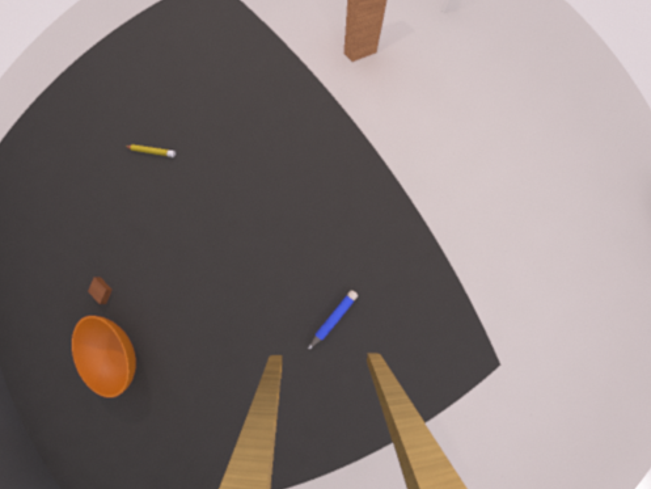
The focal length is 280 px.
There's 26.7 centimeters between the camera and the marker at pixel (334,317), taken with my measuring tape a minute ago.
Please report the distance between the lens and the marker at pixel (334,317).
Using the given value, 26.7 centimeters.

